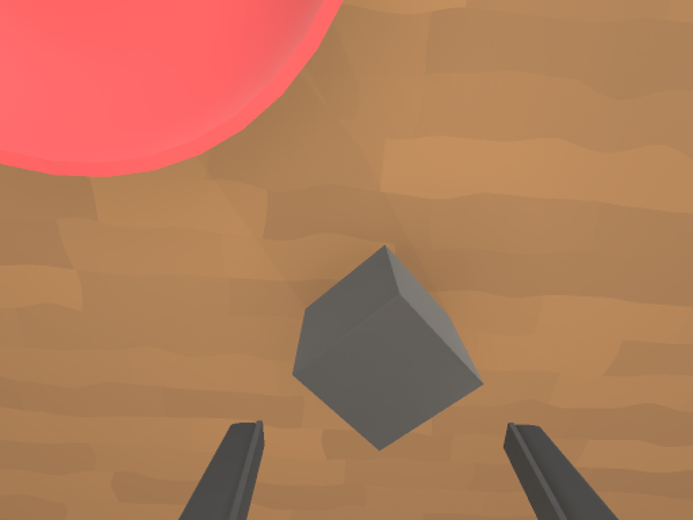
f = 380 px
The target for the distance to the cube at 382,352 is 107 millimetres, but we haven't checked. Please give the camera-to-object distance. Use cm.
8.9 cm
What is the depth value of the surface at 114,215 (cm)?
11.1 cm
